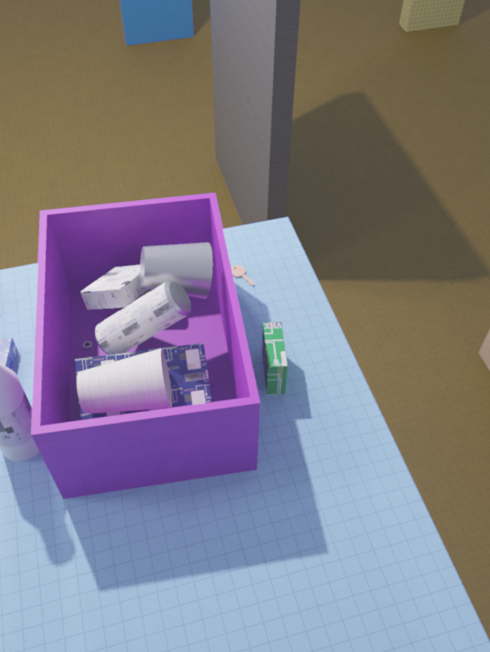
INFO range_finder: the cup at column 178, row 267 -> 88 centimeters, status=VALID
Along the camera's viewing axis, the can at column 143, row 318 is 86 centimeters out.
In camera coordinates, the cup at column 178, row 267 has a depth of 88 centimeters.
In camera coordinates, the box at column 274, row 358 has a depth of 92 centimeters.
